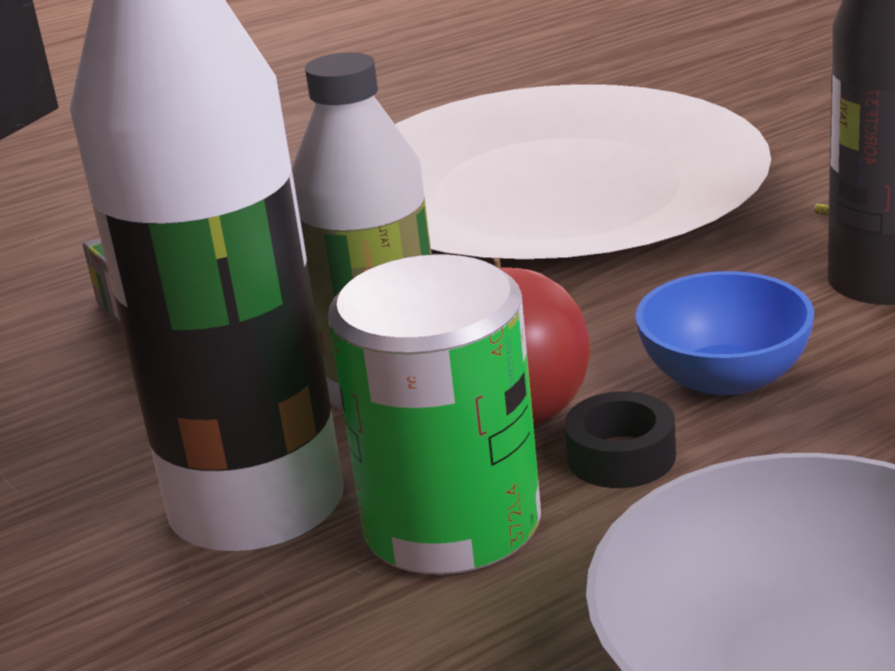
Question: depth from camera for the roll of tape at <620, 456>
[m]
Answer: 0.653 m.

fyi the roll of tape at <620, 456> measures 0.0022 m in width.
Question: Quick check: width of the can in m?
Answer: 0.071 m.

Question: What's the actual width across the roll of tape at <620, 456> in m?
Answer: About 0.047 m, going by the photo. Is 0.0022 m a typo?

